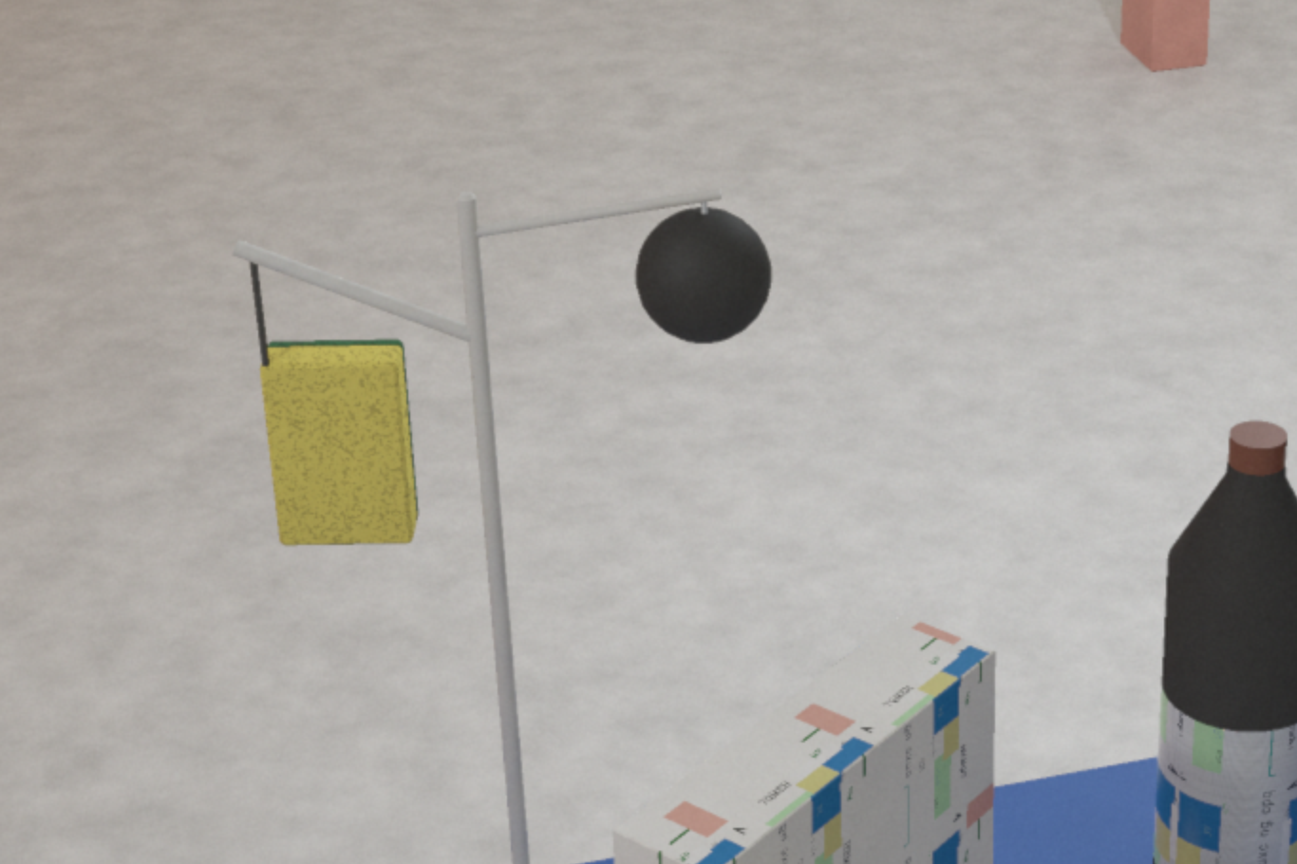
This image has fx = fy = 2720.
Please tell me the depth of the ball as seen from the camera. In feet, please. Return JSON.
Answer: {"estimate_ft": 4.2}
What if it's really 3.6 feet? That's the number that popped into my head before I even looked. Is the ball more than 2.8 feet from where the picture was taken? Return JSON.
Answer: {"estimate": true}
